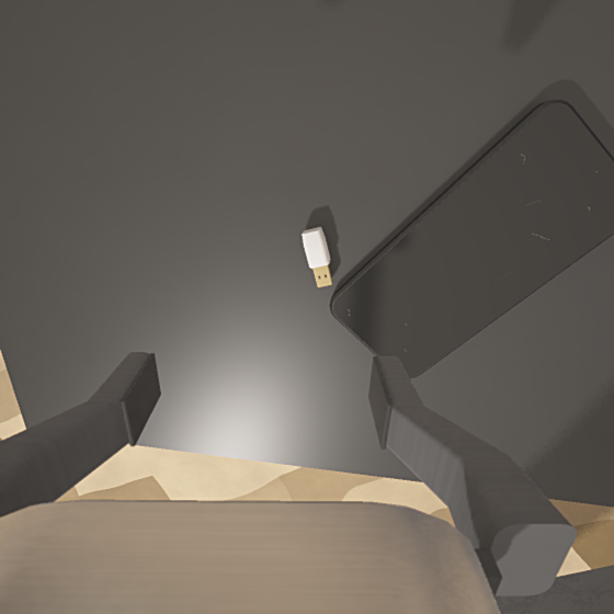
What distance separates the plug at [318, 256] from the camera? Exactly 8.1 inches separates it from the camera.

8.1 inches

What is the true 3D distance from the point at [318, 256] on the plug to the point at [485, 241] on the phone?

3.3 inches

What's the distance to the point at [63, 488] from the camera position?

3.8 inches

